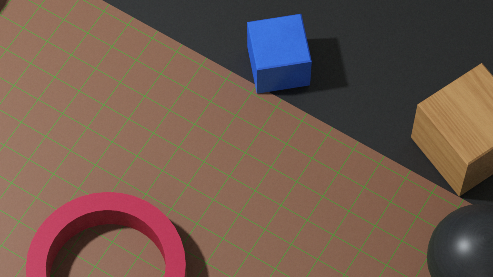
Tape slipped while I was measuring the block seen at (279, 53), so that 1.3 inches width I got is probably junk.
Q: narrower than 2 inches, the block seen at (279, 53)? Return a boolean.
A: true
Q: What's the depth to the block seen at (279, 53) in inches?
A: 45.8 inches
